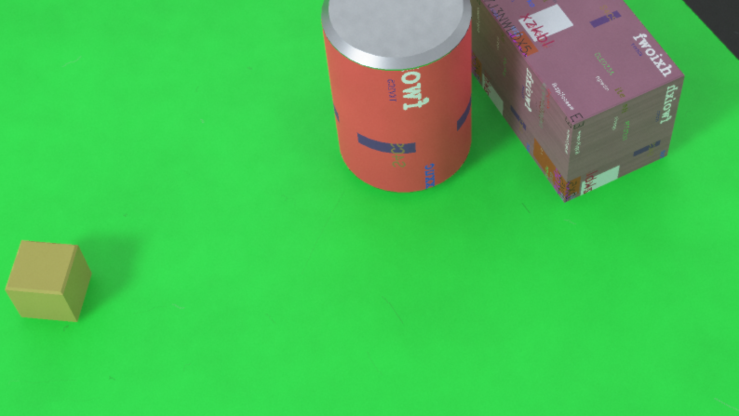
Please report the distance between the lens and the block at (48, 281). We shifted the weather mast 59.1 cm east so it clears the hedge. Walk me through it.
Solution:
Physical size ≈ 4.0 cm
Edge pixels: (9, 277), (87, 284)
Size in the image = √((87 − 9)² + (284 − 277)²) = 78 px
Focal length ≈ 1280 px
Depth = focal length × physical size / size in the image = 1280 × 4.0 / 78 = 65.6 cm
